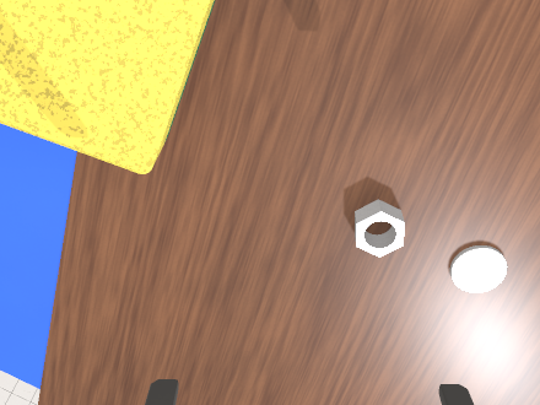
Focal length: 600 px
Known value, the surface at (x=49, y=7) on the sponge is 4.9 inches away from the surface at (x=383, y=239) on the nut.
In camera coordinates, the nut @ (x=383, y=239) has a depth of 8.1 inches.
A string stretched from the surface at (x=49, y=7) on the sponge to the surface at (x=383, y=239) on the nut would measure 4.9 inches.
